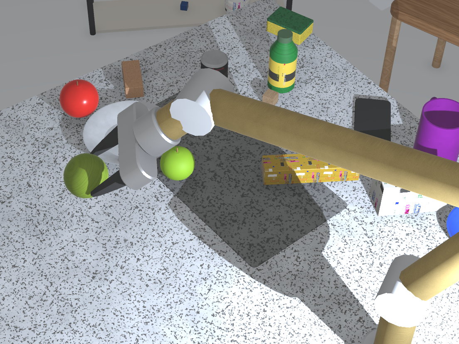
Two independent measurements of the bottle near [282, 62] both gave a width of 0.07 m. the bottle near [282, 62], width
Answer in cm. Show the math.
Physical span = 7.0 cm (given)
Answer: 7.0 cm
